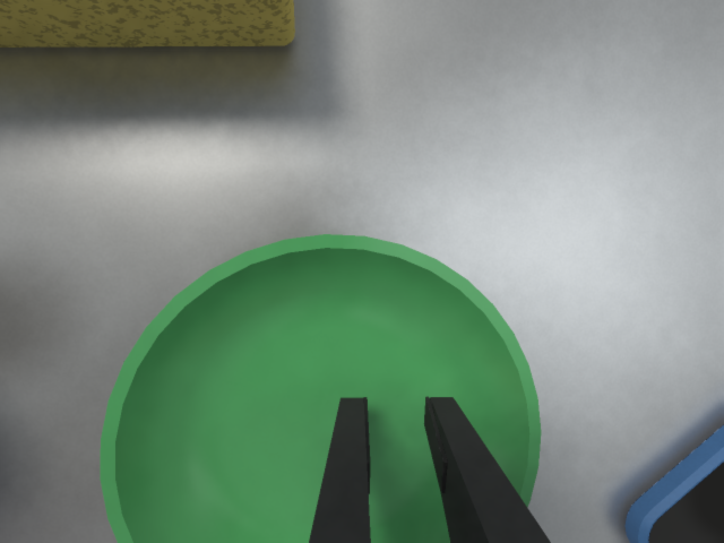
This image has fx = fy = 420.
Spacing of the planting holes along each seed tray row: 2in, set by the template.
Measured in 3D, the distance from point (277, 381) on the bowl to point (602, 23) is 5in.
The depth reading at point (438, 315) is 4in.
